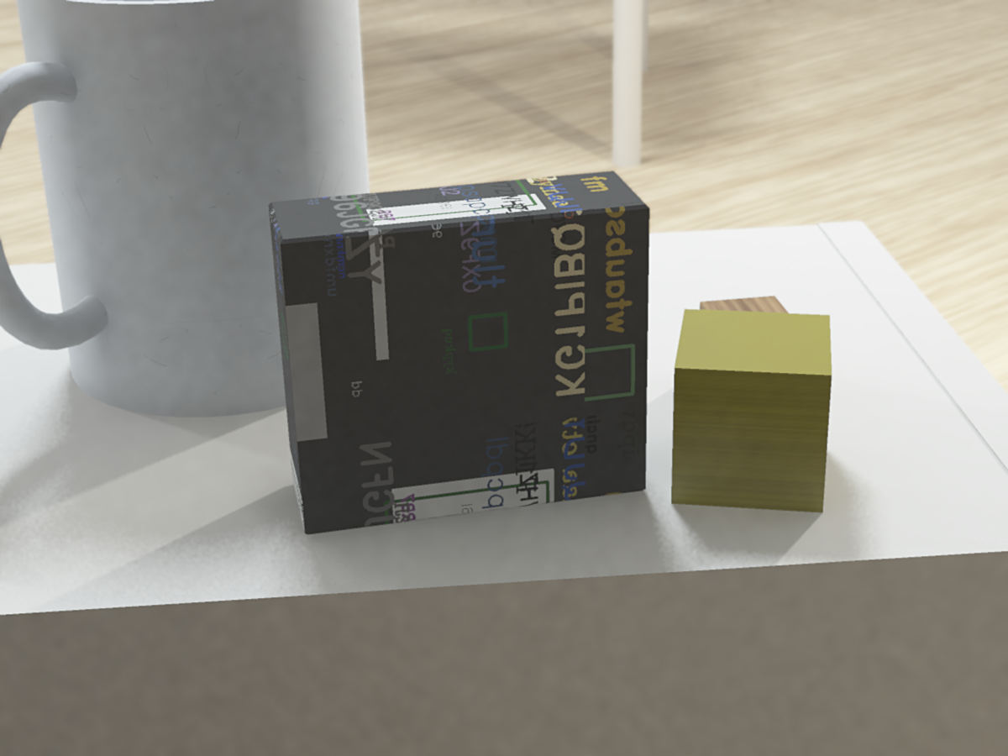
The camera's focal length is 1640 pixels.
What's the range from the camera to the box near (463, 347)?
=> About 0.381 meters.
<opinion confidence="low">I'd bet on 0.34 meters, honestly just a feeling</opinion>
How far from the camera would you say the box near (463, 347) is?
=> About 0.381 meters.
